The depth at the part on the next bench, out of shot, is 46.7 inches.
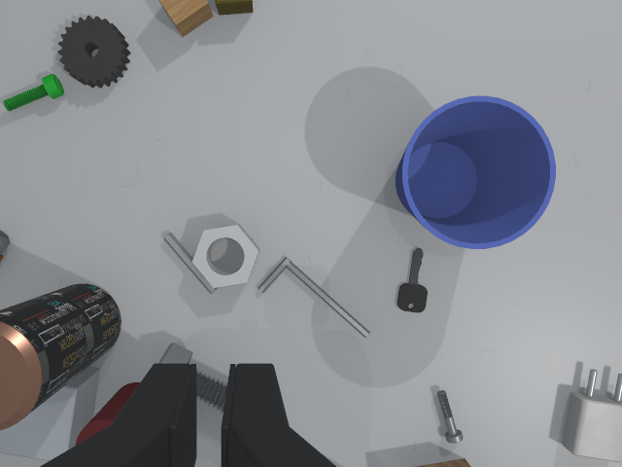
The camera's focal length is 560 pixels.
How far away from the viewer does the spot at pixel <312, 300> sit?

Approx. 15.2 inches

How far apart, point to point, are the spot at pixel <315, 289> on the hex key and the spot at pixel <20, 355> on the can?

Approx. 7.6 inches

